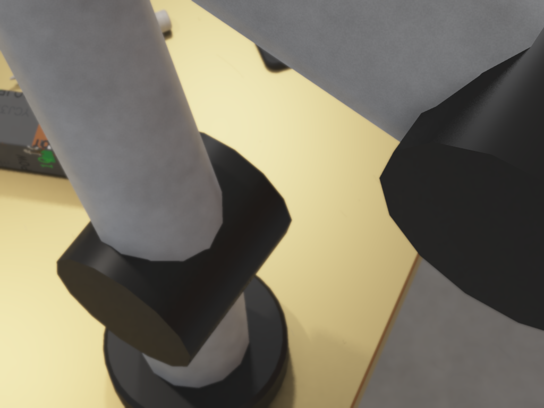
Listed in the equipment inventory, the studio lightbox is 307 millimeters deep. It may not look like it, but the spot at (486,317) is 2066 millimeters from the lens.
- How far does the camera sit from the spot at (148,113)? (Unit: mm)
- about 770 millimeters
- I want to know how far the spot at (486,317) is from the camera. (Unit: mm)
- 2066 millimeters
